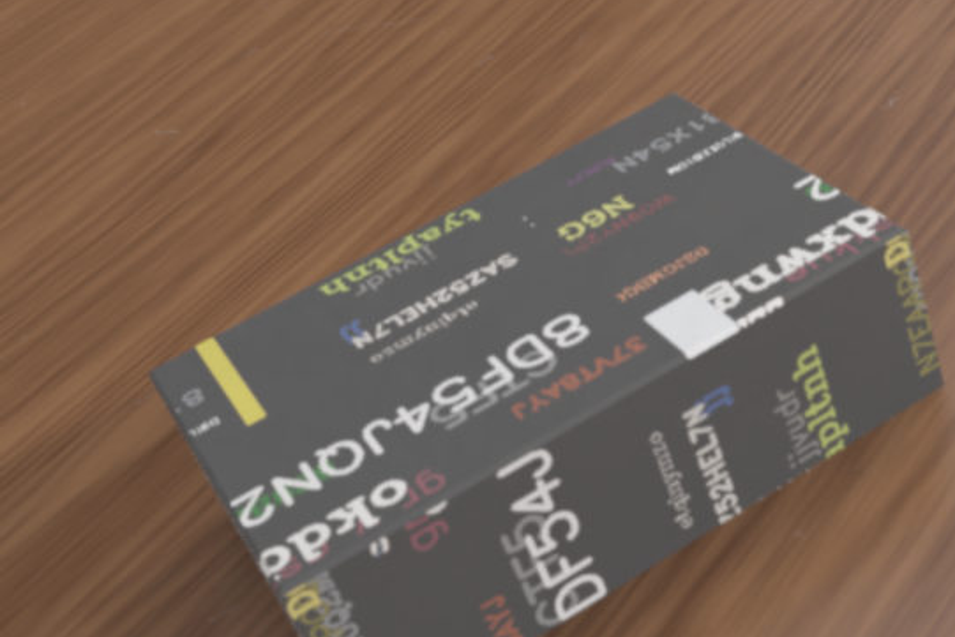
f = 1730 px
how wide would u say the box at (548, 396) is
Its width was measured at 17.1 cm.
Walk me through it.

Actual span = 17.1 cm (given)
So the width is 17.1 cm.
